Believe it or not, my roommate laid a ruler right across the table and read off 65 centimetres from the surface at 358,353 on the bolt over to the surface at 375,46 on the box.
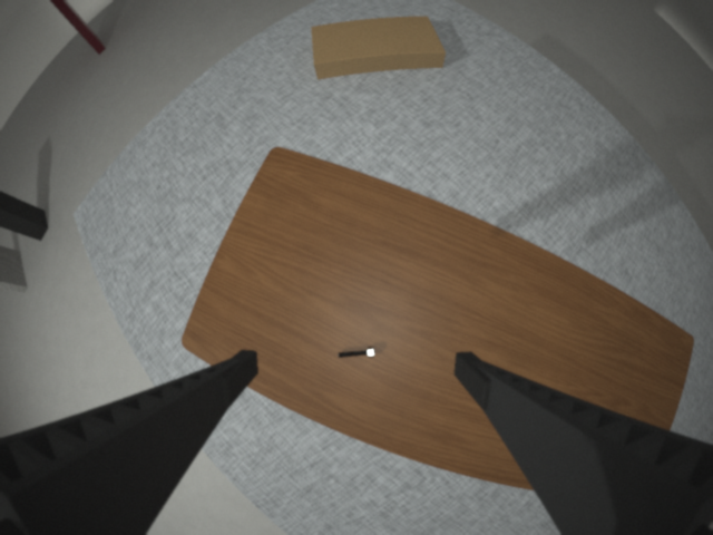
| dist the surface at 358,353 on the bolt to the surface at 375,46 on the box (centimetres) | 65 |
